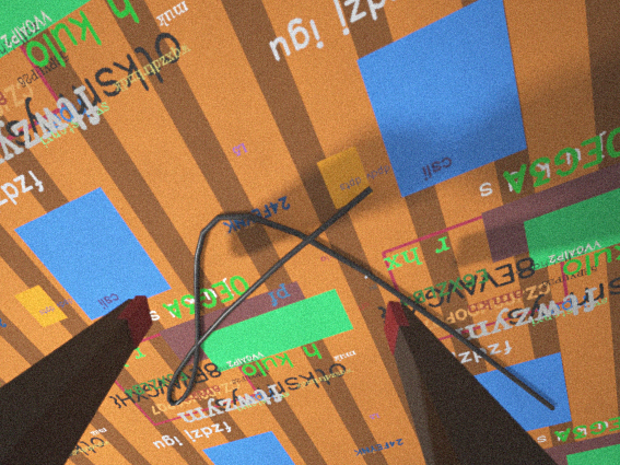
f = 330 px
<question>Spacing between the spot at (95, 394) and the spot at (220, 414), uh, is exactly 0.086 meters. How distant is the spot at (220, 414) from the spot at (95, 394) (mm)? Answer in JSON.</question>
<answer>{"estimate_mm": 86}</answer>
